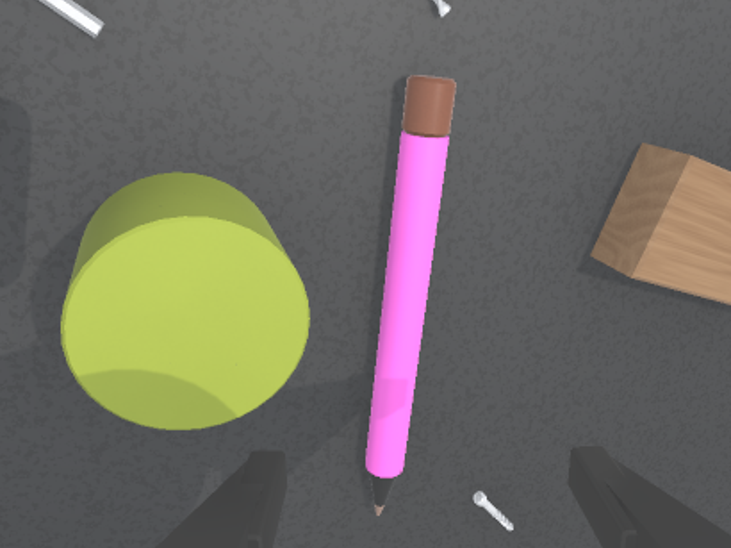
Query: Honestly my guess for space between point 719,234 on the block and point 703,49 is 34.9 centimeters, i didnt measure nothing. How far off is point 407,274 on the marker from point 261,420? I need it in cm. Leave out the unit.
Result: 6.3
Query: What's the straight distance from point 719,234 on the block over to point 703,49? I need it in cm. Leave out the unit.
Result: 5.6
